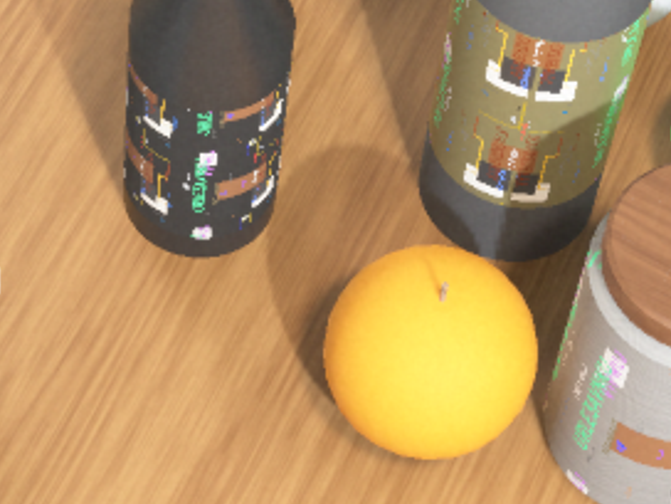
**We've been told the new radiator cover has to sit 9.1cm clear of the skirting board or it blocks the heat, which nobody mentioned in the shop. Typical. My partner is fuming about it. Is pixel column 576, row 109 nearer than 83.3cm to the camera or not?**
no

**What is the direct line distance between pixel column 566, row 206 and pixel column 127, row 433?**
I get 20.1cm.

